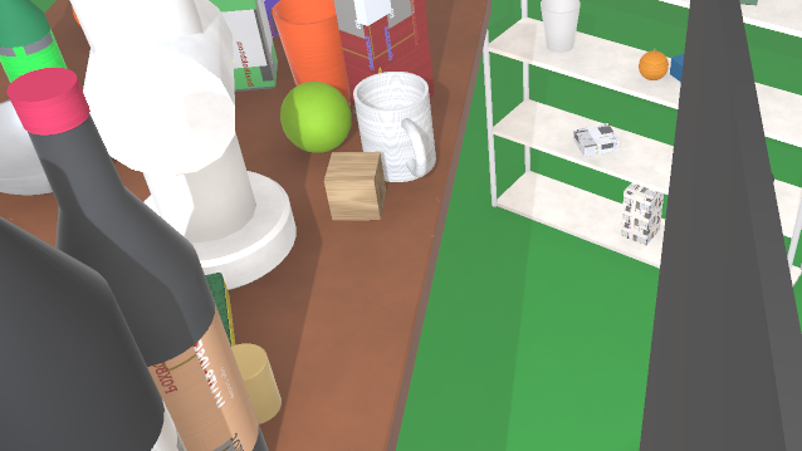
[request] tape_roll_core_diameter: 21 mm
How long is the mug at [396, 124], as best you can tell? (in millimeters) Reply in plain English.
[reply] Probably 104 mm.
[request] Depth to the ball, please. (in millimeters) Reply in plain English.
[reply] Depth: 850 mm.
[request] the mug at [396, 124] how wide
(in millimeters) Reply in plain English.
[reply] Something like 66 mm.
